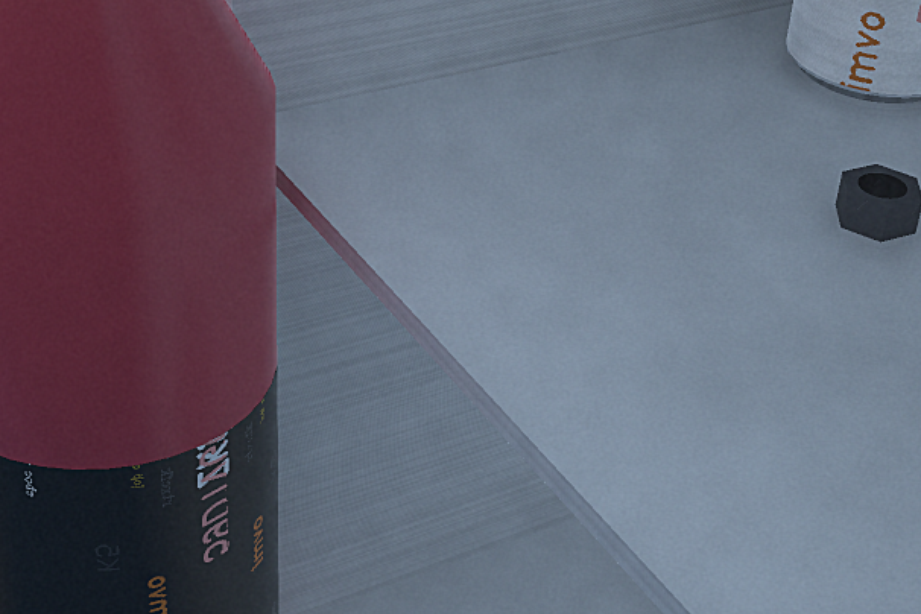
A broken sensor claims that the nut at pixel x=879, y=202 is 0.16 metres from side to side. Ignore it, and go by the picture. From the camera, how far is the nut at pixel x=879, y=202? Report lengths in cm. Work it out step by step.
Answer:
Actual size ~ 2.1 cm
Edges: (838, 192), (919, 213)
Apparent size = sqrt((919 - 838)**2 + (213 - 192)**2) = 84 px
Focal length ~ 1690 px
Depth = focal length * actual size / apparent size = 1690 * 2.1 / 84 = 42.2 cm
